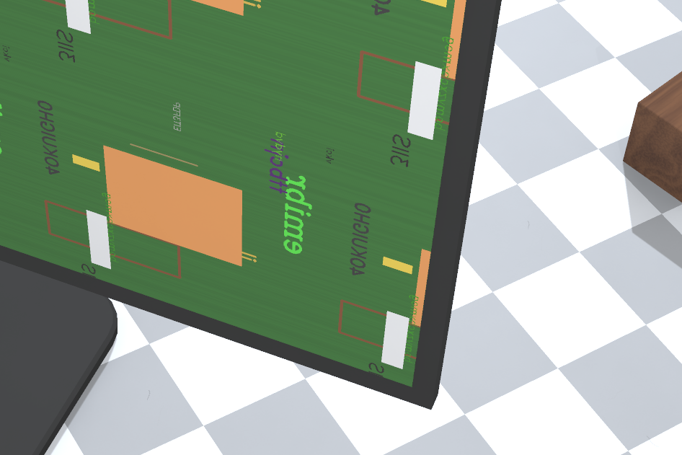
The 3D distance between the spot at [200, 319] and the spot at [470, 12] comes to 0.22m.
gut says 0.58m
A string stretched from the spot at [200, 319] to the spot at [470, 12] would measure 0.22m.
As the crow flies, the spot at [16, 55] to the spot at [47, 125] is 0.03m.
